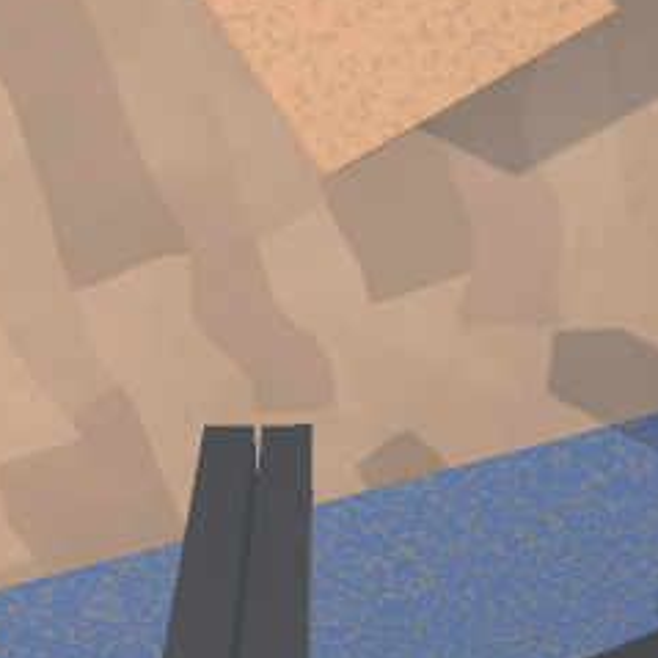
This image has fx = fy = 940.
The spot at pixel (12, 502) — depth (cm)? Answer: 26.9 cm
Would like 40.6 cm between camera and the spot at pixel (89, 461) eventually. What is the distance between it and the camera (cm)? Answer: 26.2 cm
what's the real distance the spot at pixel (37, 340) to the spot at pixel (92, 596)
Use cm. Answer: 8.9 cm
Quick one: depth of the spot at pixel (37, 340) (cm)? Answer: 24.1 cm
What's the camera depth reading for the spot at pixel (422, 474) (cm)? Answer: 27.1 cm
